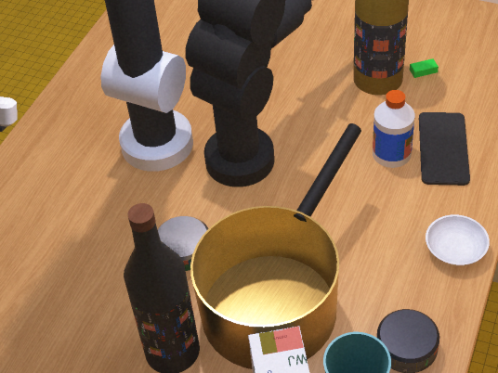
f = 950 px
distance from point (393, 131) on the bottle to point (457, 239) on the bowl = 0.19 m
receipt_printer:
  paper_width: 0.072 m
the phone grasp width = 0.08 m
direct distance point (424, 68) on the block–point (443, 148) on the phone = 0.19 m
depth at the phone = 1.55 m
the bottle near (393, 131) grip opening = 0.06 m
